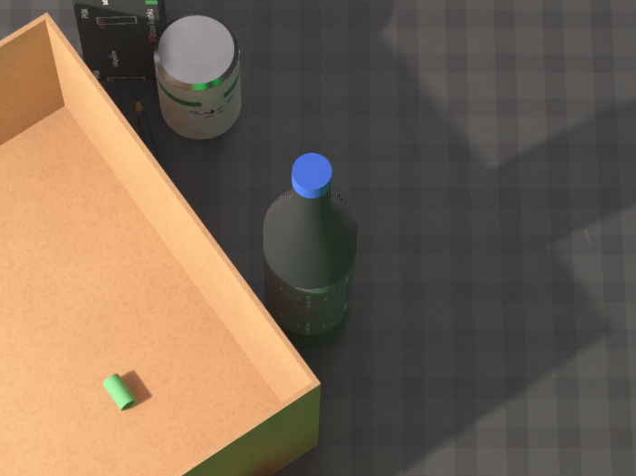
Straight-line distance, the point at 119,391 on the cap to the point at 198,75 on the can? As the crow flies, the point at 119,391 on the cap to the point at 198,75 on the can is 0.28 meters.
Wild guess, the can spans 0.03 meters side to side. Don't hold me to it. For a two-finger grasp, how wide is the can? The true width of the can is 0.07 meters.
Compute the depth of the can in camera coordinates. The can is at a depth of 1.84 meters.
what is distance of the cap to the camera The depth of the cap is 1.85 meters.
